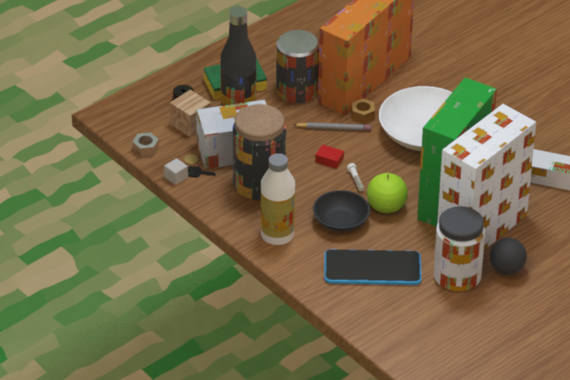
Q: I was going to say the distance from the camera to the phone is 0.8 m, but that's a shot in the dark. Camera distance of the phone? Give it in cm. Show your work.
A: Real size ~ 15.4 cm
Endpoints: (324, 266), (420, 268)
Size in pixels = sqrt((420 - 324)**2 + (268 - 266)**2) = 96 px
Focal length ~ 2470 px
Distance = focal length * real size / size in pixels = 2470 * 15.4 / 96 = 396.2 cm
